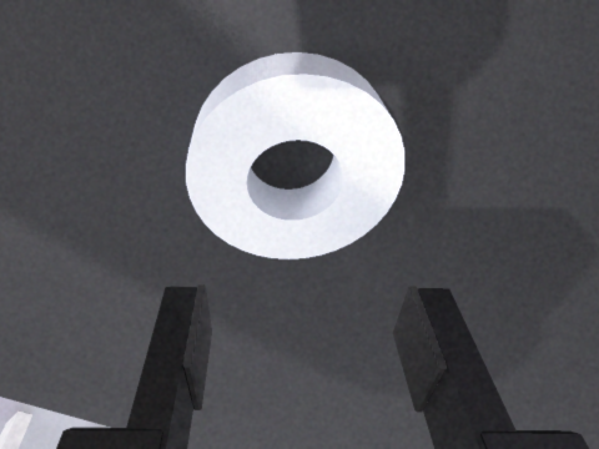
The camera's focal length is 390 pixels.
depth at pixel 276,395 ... 0.265 meters
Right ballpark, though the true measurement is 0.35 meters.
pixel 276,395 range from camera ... 0.35 meters
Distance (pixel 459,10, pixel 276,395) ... 0.318 meters
